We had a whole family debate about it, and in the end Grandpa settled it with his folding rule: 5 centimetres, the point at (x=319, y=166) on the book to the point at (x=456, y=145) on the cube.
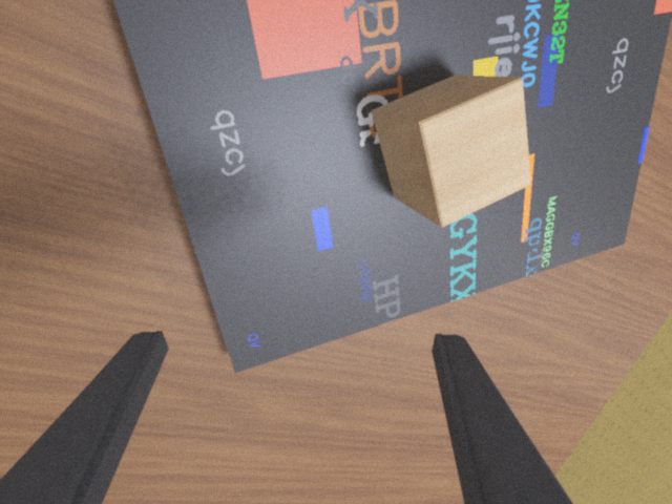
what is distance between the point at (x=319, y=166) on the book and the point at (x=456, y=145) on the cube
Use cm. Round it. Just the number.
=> 5
